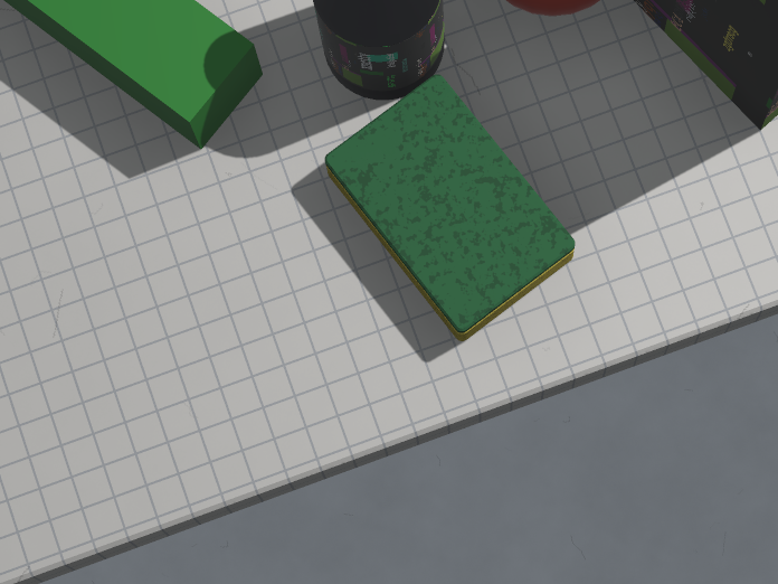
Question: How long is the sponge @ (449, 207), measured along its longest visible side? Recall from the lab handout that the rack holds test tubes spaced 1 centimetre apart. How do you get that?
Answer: Distance ≈ 108.7 cm
Opposite edges: (379, 116), (521, 297)
Size in the image = √((521 - 379)² + (297 - 116)²) = 230 px
Focal length ≈ 2400 px
Physical size = distance · size in the image / focal length = 108.7 · 230 / 2400 = 10.4 cm
